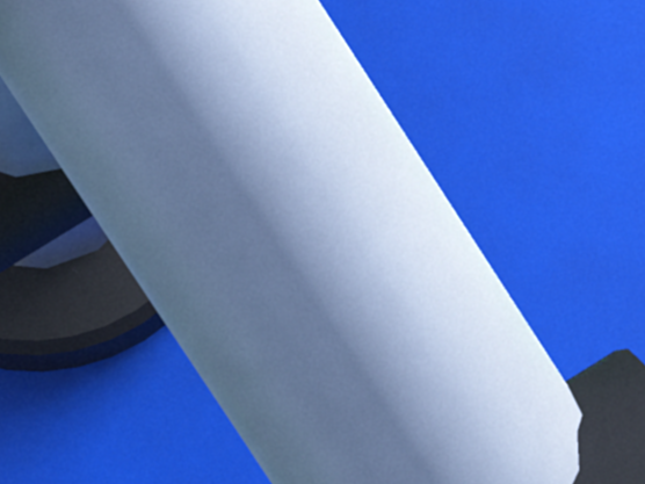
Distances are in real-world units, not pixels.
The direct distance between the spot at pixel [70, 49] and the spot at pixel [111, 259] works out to 0.5 m.
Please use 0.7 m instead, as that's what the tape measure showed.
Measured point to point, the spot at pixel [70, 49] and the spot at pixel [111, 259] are 0.7 m apart.
